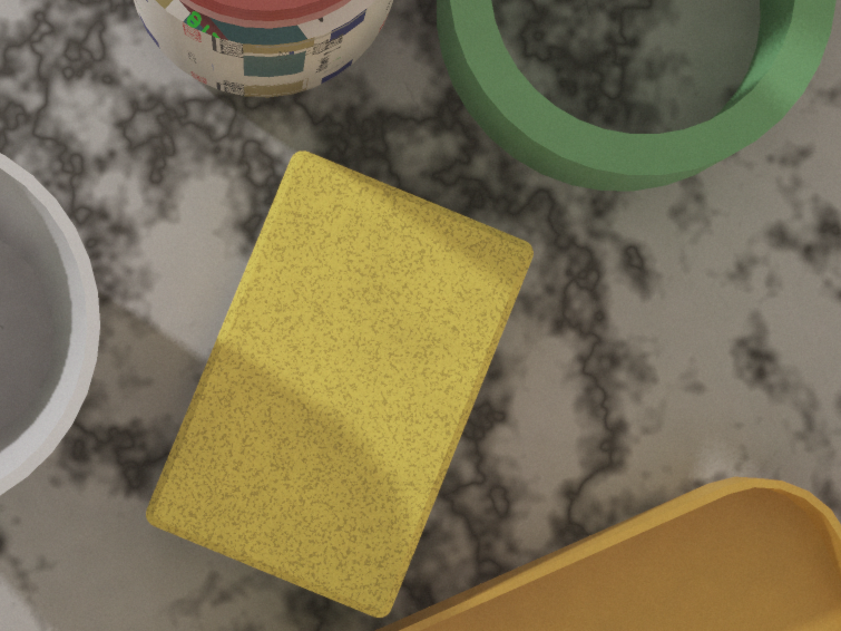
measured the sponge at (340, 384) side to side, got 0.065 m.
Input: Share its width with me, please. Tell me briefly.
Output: The sponge at (340, 384) has a width of 0.065 m.
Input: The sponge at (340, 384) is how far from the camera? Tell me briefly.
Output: The sponge at (340, 384) sits 0.683 m from the camera.
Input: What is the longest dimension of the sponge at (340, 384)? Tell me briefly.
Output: The span of the sponge at (340, 384) along its longest direction is 0.1 m.
